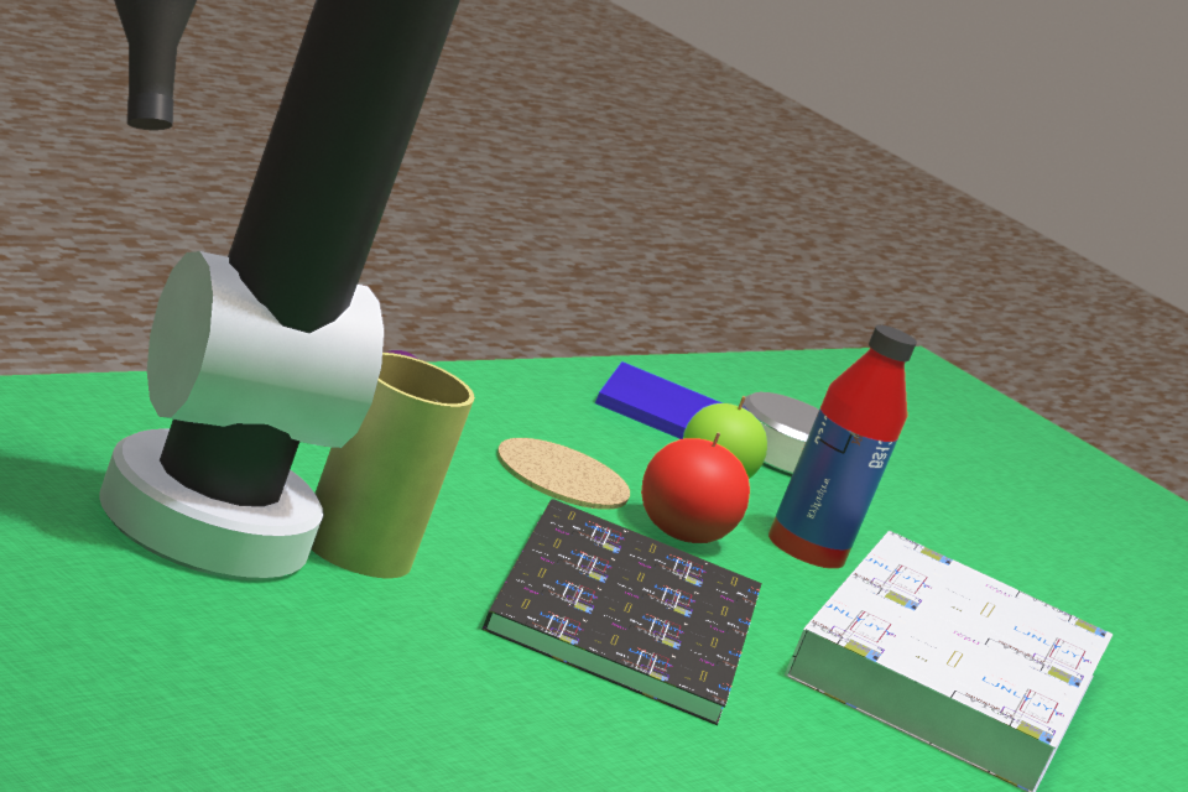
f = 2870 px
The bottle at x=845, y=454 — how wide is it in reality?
approximately 0.06 meters
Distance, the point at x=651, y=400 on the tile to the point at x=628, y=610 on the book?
approximately 0.43 meters
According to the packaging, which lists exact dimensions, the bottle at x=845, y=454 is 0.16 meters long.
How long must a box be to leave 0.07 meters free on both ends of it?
0.3 meters
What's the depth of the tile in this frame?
approximately 2.01 meters
